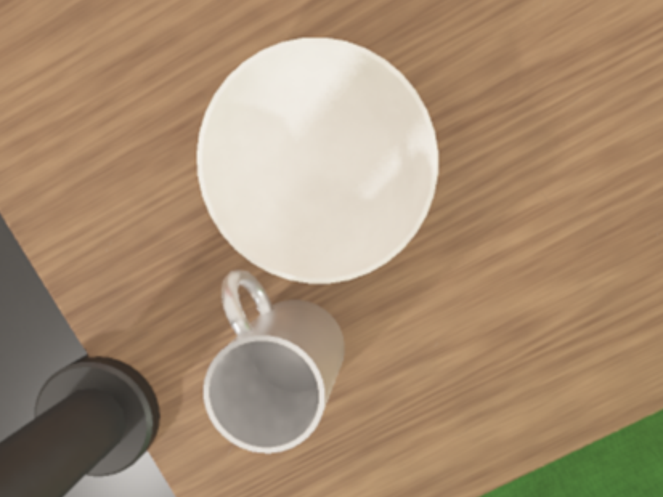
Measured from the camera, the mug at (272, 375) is 0.544 m away.
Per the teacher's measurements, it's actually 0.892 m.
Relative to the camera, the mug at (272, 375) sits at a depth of 0.892 m.
